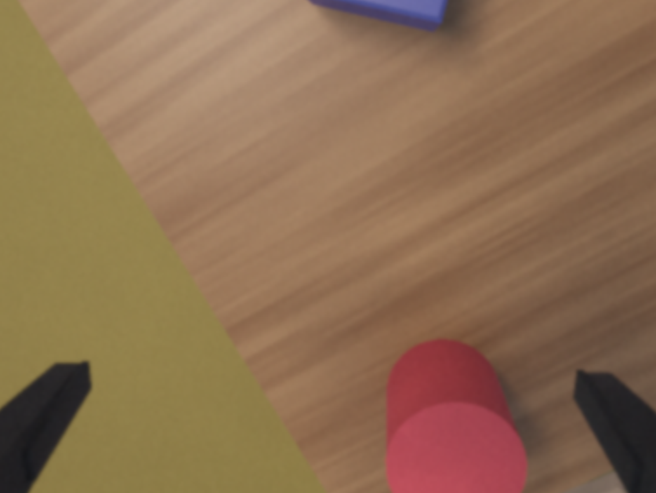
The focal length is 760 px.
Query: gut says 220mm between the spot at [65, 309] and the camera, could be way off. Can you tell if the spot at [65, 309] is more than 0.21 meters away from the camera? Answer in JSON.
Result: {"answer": true}
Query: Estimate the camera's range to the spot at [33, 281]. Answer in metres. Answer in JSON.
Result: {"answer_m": 0.297}
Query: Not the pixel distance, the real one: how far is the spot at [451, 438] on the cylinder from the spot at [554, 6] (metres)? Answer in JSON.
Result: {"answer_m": 0.149}
